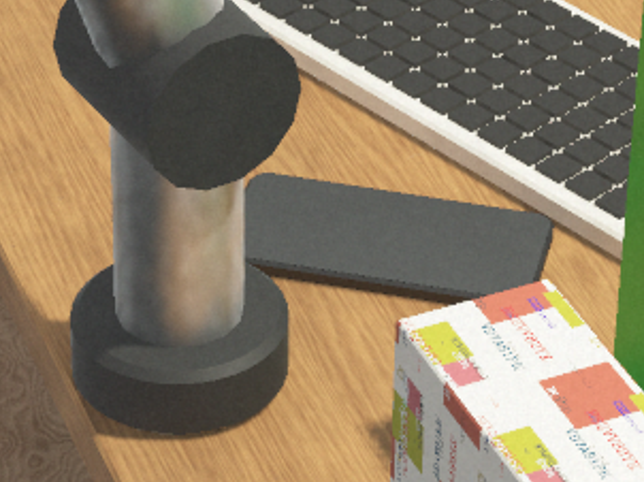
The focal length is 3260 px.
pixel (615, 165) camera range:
1.5 m
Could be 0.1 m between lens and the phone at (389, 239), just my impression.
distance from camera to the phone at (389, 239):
1.5 m
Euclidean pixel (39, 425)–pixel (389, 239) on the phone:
1 m
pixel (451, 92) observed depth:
1.6 m
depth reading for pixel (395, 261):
1.5 m
